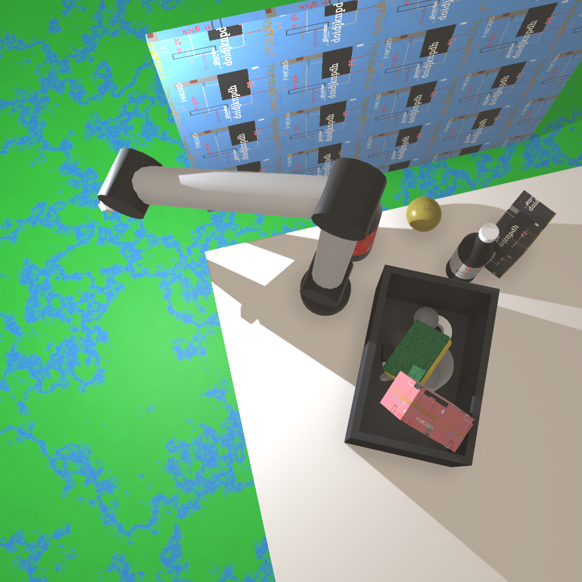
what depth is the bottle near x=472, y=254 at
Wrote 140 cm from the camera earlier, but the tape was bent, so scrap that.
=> ~126.3 cm
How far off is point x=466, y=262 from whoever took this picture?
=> ~129.1 cm
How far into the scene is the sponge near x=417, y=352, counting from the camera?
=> ~122.9 cm
